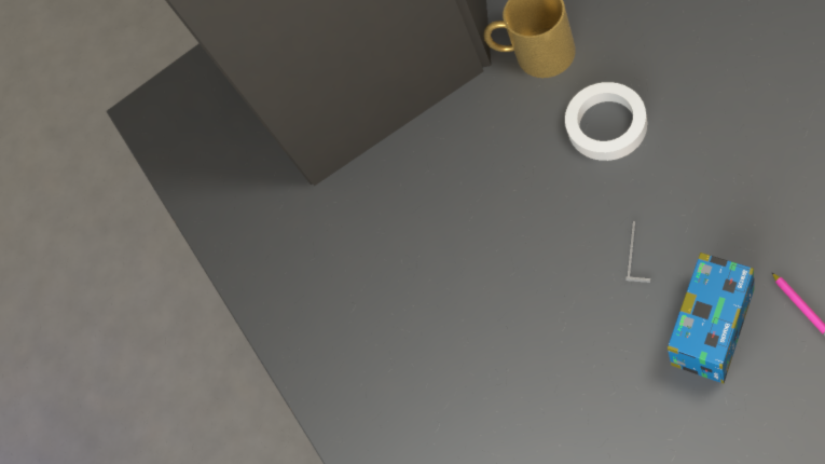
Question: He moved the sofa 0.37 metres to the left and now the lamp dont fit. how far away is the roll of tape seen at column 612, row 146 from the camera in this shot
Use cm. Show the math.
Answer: Physical size ≈ 10.9 cm
Edges: (565, 121), (646, 121)
Apparent size = 646 − 565 = 81 px
Focal length ≈ 1080 px
Distance from the camera = focal length × physical size / apparent size = 1080 × 10.9 / 81 = 145.3 cm
